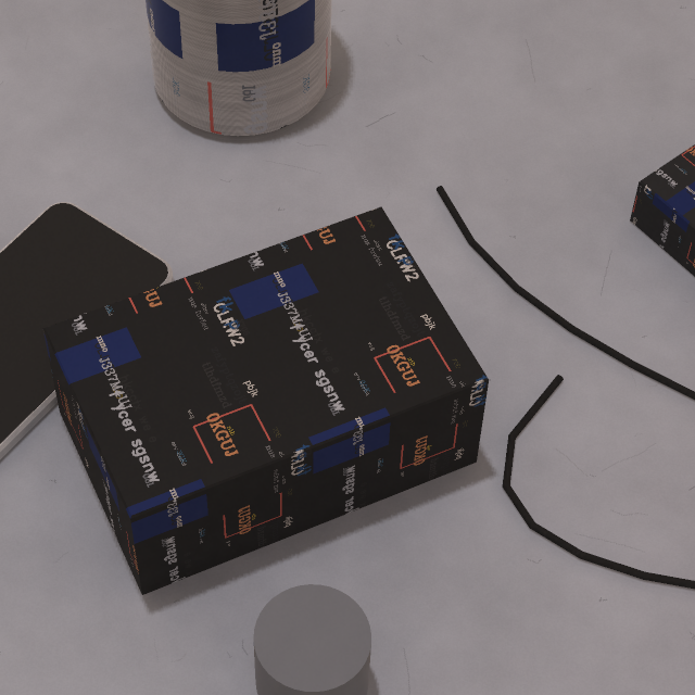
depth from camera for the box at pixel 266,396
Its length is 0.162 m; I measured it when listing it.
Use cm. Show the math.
Real size ≈ 16.2 cm (given)
Edges: (84, 465), (450, 319)
Size in the image = √((450 − 84)² + (465 − 319)²) = 394 px
Focal length ≈ 1830 px
Distance from the camera = focal length × real size ÷ size in the image = 1830 × 16.2 ÷ 394 = 75.2 cm
